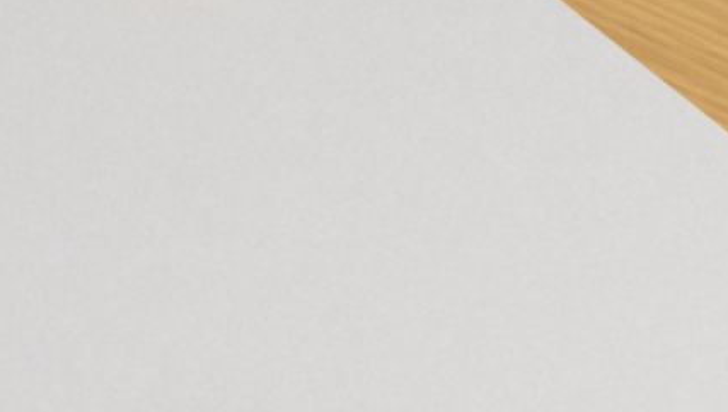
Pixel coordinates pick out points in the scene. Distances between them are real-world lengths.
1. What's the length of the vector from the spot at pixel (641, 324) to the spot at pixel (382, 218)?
approximately 0.085 m
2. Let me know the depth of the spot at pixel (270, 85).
approximately 0.84 m
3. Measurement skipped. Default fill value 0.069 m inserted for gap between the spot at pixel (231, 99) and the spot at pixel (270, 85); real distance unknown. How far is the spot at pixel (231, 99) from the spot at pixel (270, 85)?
approximately 0.013 m
